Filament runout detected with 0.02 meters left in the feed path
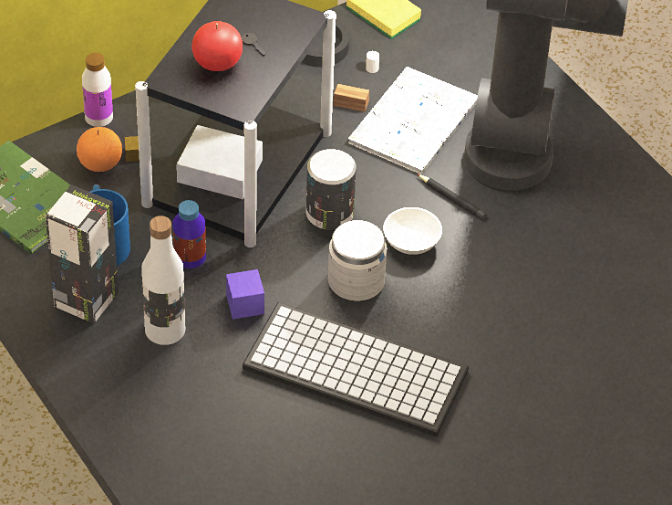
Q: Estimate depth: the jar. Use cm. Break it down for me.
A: True span ≈ 8.3 cm
Opposite edges: (328, 260), (385, 260)
Span in the image = 385 - 328 = 57 px
Focal length ≈ 2180 px
Depth = focal length · true span / span in the image = 2180 · 8.3 / 57 = 317.4 cm
